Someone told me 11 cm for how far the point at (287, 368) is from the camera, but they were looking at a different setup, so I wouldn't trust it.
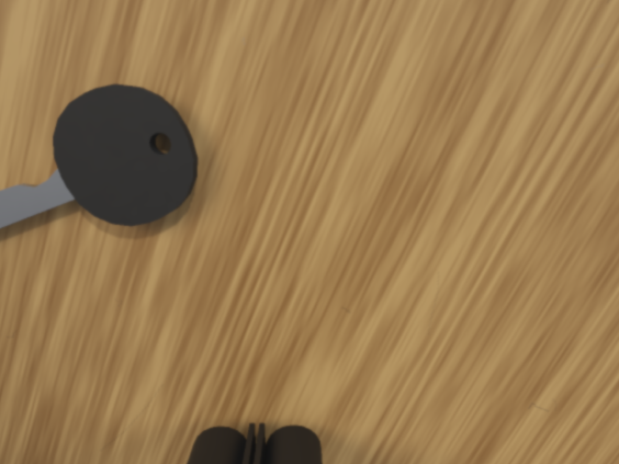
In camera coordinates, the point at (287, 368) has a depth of 9.4 cm.
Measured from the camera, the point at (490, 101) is 7.7 cm away.
